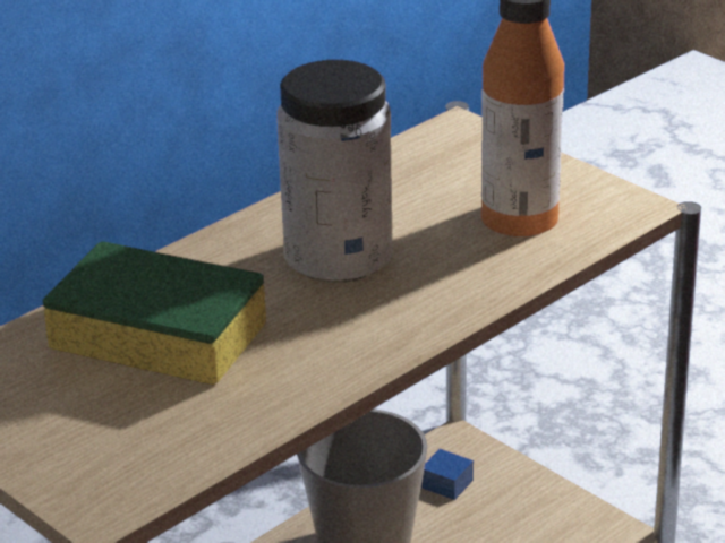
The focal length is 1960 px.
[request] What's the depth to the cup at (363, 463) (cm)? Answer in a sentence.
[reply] Along the camera's viewing axis, the cup at (363, 463) is 137.6 centimetres out.
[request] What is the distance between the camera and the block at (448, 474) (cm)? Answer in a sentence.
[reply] The camera sees the block at (448, 474) at a depth of 141.4 centimetres.
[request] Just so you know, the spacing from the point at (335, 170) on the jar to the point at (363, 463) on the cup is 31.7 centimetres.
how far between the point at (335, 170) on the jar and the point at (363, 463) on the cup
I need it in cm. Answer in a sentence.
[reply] Measured point to point, the point at (335, 170) on the jar and the point at (363, 463) on the cup are 31.7 centimetres apart.
